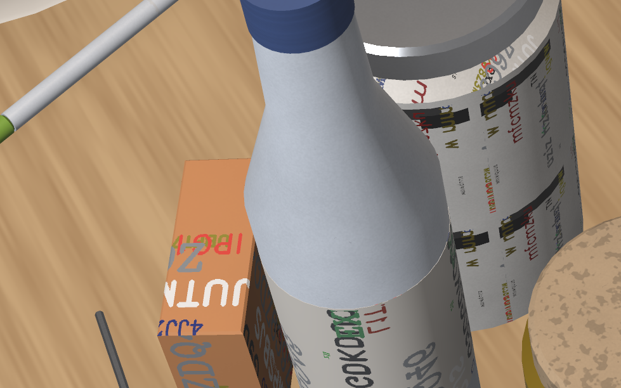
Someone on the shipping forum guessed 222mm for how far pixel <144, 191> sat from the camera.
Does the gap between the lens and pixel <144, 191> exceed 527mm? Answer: yes
